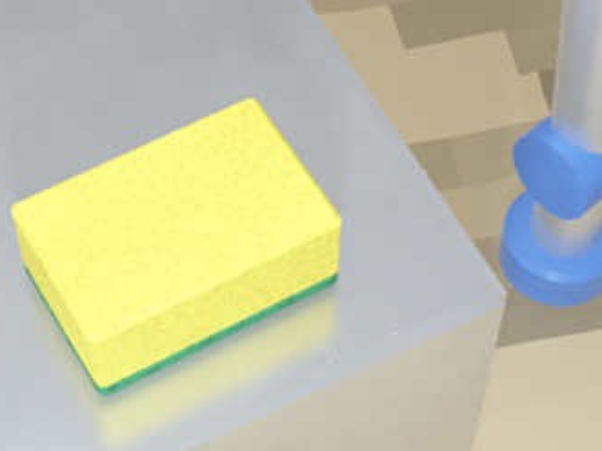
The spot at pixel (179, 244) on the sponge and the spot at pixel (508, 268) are 484 mm apart.
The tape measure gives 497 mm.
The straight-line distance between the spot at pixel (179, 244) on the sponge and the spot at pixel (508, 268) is 497 mm.
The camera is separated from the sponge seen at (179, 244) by 599 mm.
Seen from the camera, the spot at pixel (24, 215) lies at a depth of 604 mm.
